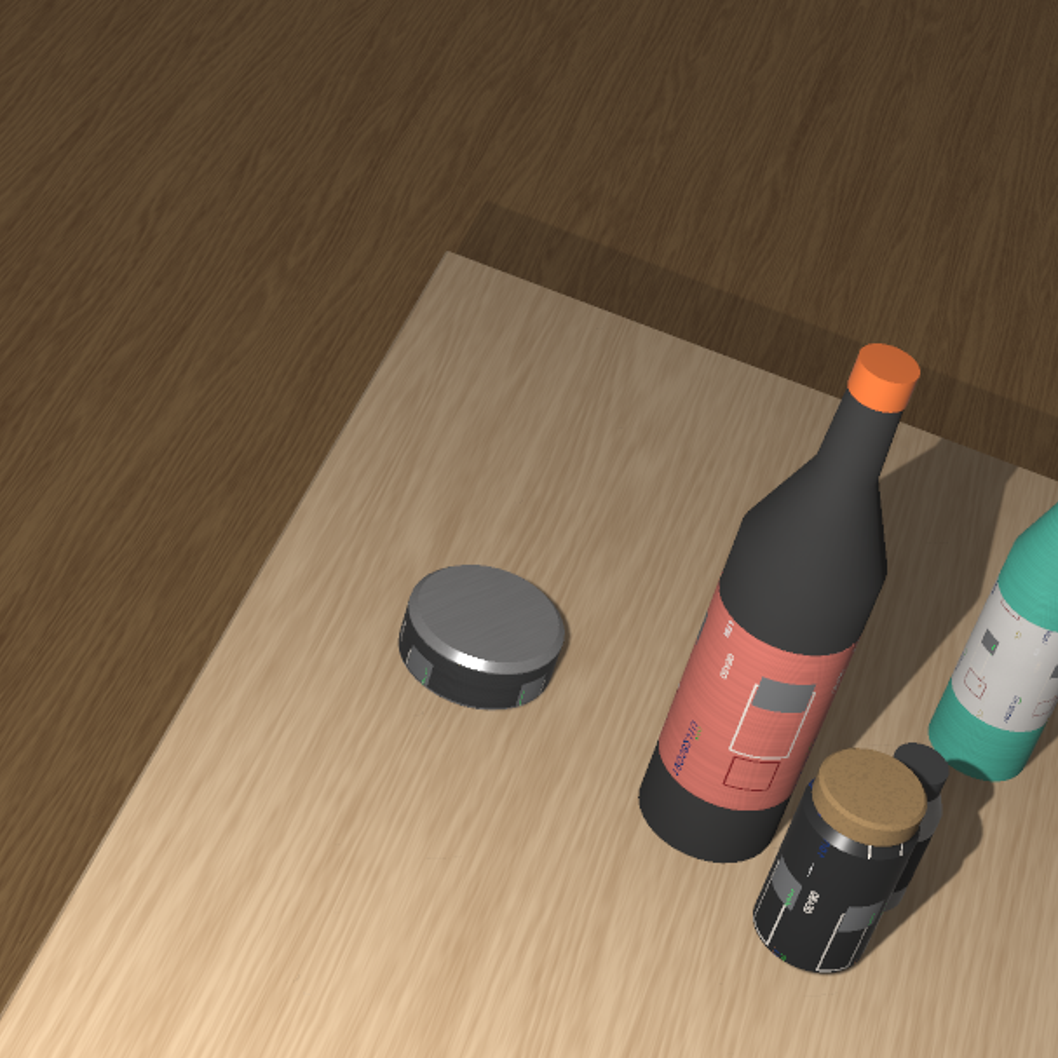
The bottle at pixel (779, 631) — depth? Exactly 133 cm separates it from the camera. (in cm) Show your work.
Distance ≈ 133.0 cm, as given
There's nothing to calculate: the depth is 133.0 cm.
